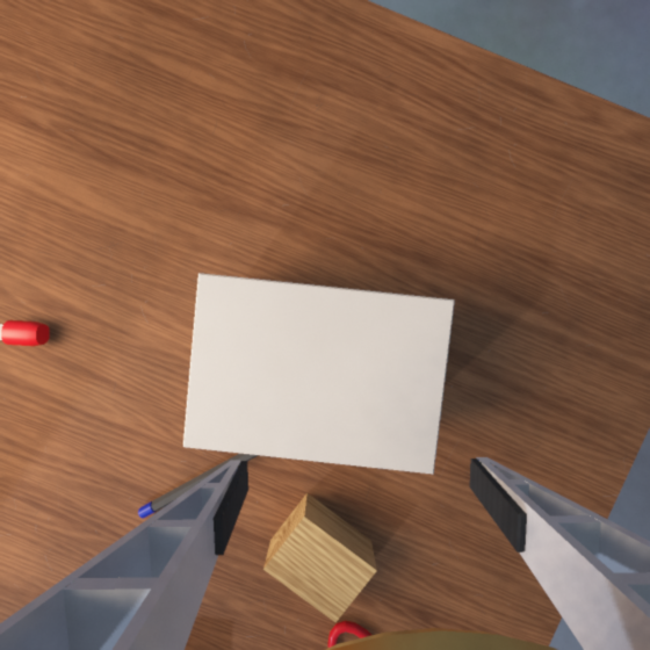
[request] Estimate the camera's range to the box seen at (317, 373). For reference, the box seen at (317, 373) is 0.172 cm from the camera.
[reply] Roughly 0.172 m. The 0.172 cm figure must have the wrong number or unit.
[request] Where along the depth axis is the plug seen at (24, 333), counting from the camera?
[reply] 0.237 m
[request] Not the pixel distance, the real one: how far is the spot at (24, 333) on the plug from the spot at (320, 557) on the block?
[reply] 0.261 m
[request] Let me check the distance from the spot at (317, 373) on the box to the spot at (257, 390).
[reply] 0.033 m
